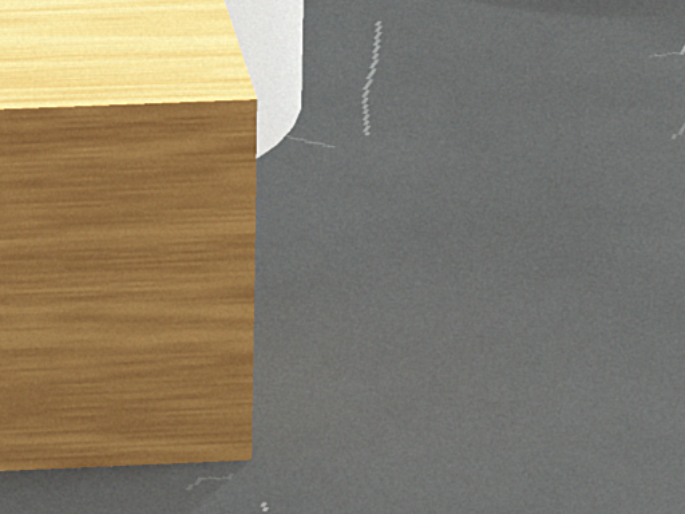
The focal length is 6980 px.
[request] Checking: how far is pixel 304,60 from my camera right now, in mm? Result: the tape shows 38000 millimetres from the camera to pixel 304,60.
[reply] That 38000 millimetres doesn't fit this picture. I'd estimate 970 millimetres.
